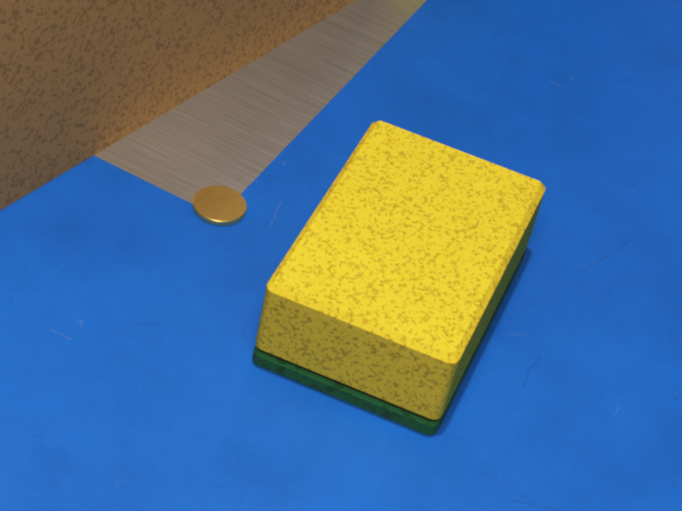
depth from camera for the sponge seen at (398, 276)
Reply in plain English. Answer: The sponge seen at (398, 276) sits 57.2 centimeters from the camera.
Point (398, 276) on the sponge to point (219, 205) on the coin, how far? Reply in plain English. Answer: The segment joining point (398, 276) on the sponge and point (219, 205) on the coin has a length of 8.5 centimeters.
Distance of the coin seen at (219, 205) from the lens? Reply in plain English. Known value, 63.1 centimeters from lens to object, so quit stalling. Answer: Seen from the camera, the coin seen at (219, 205) lies at a depth of 63.1 centimeters.
